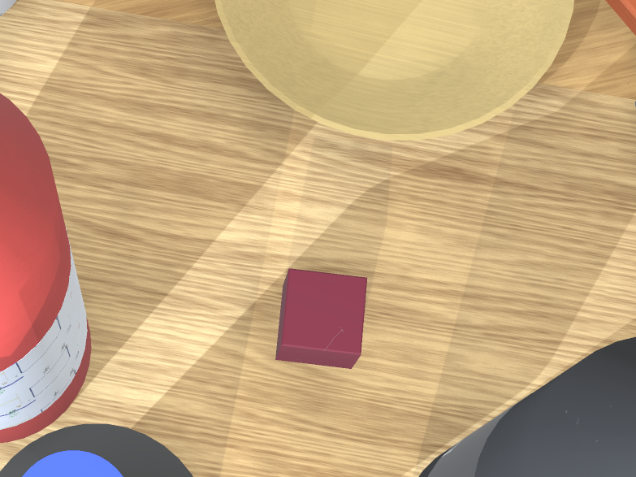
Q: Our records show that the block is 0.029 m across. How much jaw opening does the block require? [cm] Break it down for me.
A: Real size = 2.9 cm (your figure)
So the width is 2.9 cm.
